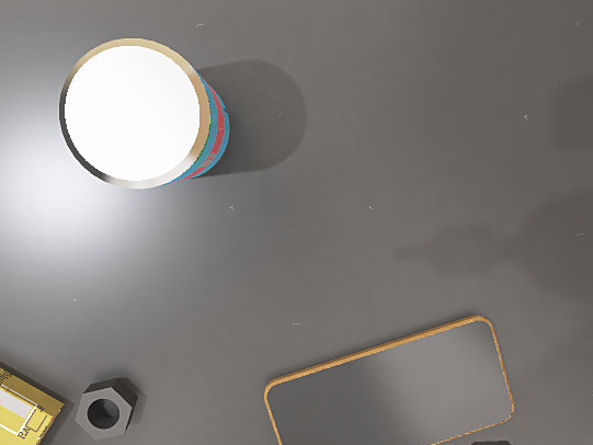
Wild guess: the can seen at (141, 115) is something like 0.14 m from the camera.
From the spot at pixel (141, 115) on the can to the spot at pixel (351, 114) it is 0.163 m.
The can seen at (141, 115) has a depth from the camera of 0.269 m.
